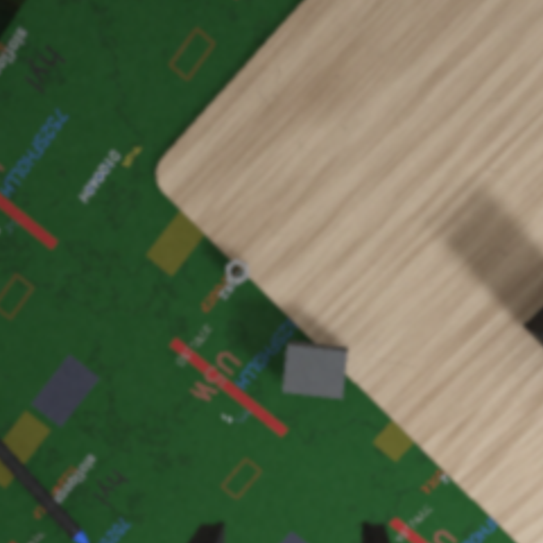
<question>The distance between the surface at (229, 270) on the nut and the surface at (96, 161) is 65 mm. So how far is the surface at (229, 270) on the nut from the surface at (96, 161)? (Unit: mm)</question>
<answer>65 mm</answer>
